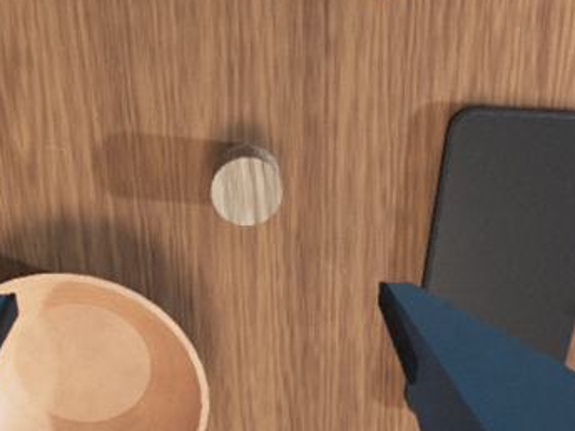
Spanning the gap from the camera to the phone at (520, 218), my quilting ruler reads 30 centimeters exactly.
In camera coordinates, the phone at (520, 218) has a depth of 30 centimeters.
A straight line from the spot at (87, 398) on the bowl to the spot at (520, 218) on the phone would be 20.4 centimeters long.
